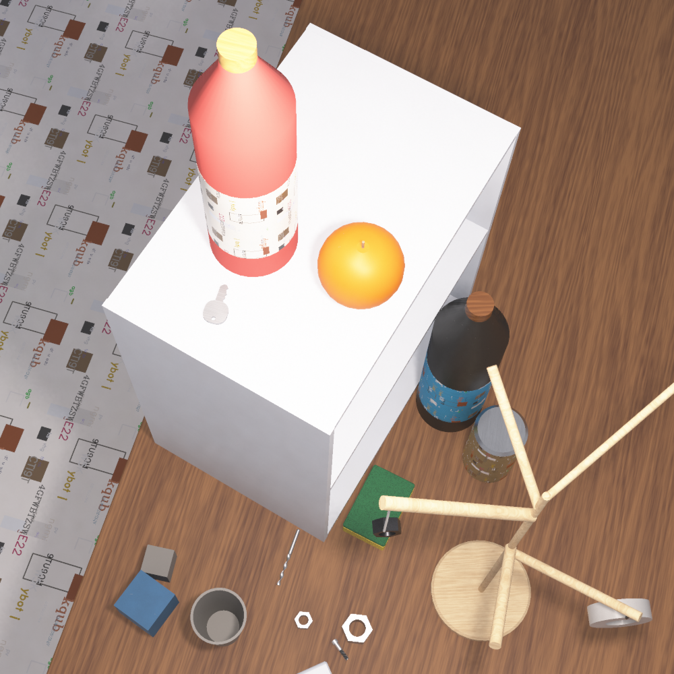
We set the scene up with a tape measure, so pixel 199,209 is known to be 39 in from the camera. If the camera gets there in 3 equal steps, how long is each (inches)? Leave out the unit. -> 13
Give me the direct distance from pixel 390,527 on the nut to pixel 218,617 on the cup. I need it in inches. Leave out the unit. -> 13
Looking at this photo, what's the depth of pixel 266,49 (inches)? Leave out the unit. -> 88
